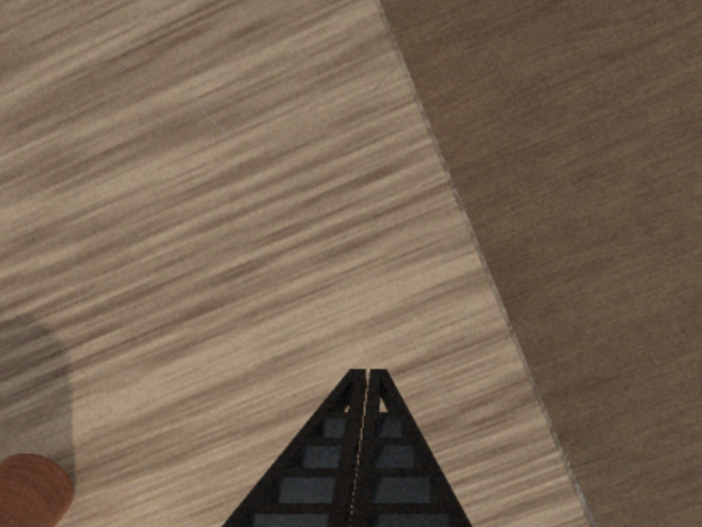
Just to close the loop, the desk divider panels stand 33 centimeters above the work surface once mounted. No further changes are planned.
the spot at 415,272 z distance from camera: 21.8 centimeters
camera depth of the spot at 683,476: 97.4 centimeters
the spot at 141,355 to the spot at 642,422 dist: 93.4 centimeters
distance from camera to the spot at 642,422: 95 centimeters
